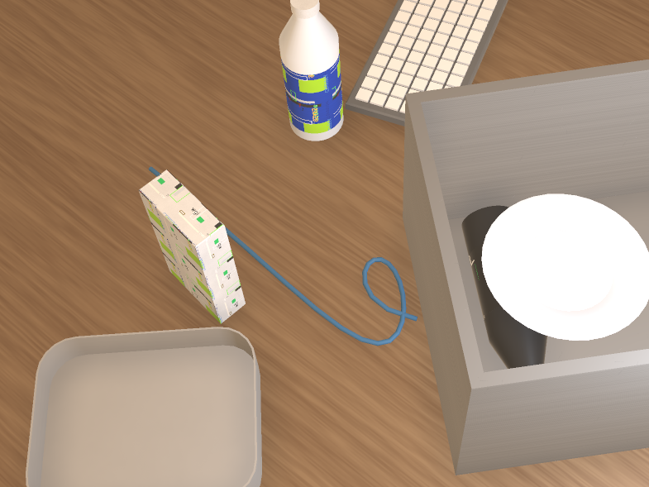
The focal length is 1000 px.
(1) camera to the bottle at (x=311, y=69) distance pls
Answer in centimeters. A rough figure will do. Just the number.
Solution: 108
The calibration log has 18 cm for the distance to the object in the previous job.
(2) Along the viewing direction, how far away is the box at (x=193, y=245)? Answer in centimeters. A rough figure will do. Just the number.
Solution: 93
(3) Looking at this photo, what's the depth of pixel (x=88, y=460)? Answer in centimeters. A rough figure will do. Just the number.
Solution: 100
